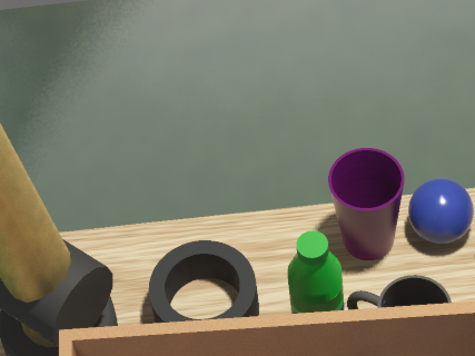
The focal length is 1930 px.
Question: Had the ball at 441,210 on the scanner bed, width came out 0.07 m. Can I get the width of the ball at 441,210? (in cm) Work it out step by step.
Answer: Physical size ≈ 7.0 cm (from the question)
Answer: 7.0 cm
